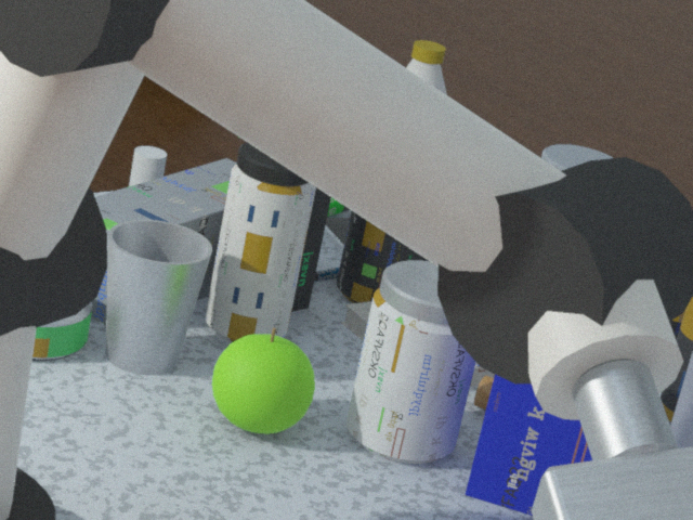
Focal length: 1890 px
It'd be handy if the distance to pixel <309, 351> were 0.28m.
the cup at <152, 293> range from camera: 1.35m
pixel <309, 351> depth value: 1.47m
